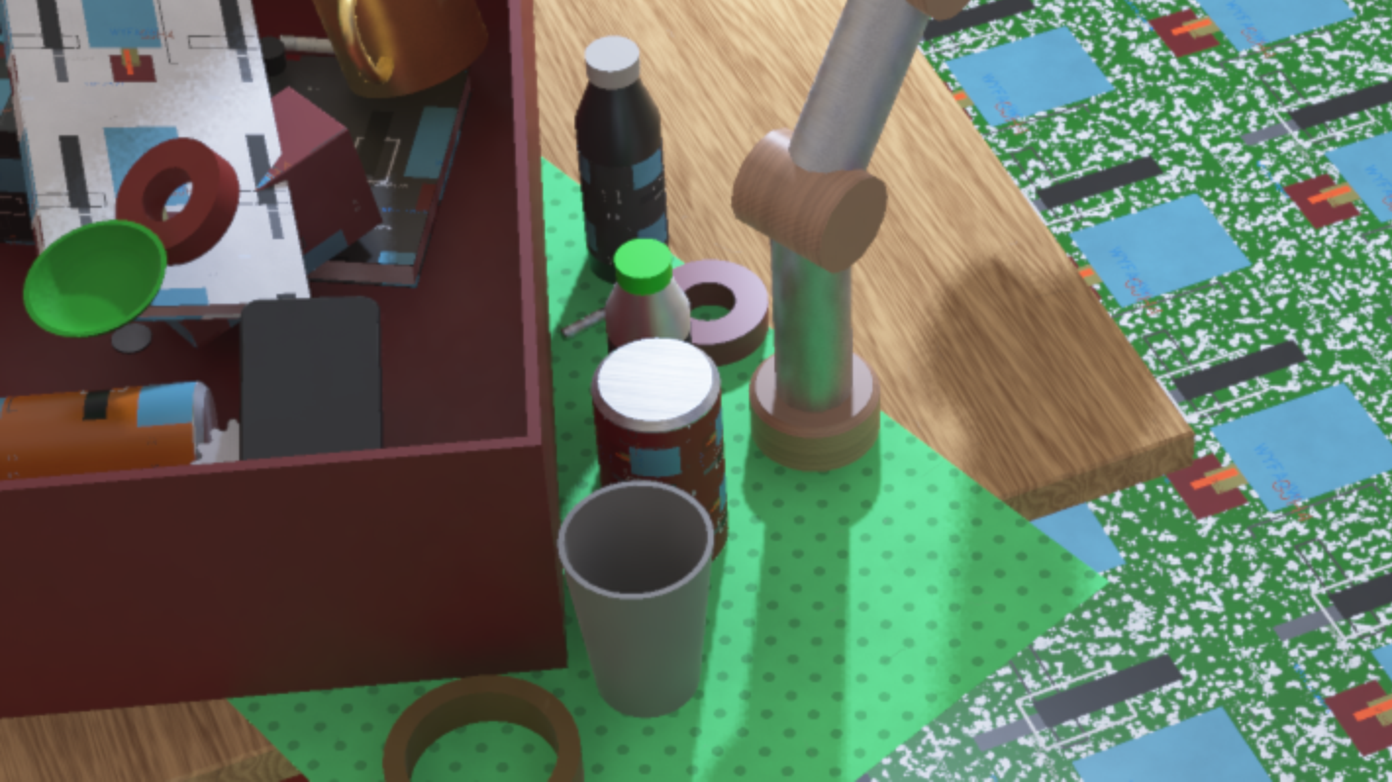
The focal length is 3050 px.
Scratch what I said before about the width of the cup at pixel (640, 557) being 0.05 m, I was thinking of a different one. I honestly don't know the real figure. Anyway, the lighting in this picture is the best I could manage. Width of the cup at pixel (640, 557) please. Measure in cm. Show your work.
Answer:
Depth: about 148.9 cm
Opposite edges: (573, 598), (706, 598)
Size in the image = 706 - 573 = 133 px
Real size = depth * size in the image / focal length = 148.9 * 133 / 3050 = 6.5 cm
